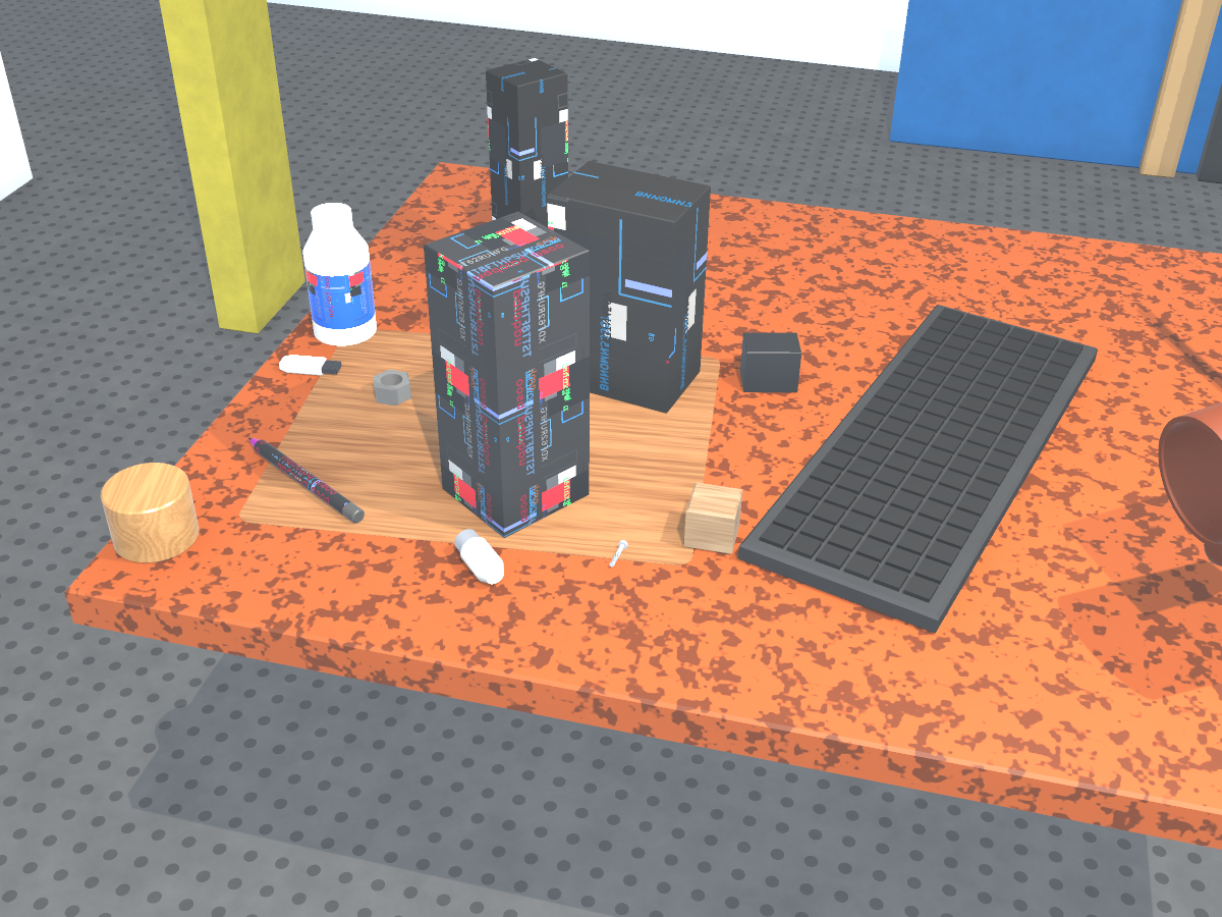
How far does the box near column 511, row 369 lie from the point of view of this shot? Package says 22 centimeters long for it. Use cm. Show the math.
True size = 22.0 cm, as given
Endpoints: (503, 217), (527, 525)
Size in pixels = sqrt((527 - 503)^2 + (525 - 217)^2) = 309 px
Focal length: about 1350 px
Distance from the camera = focal length * true size / size in pixels = 1350 * 22.0 / 309 = 96.1 cm
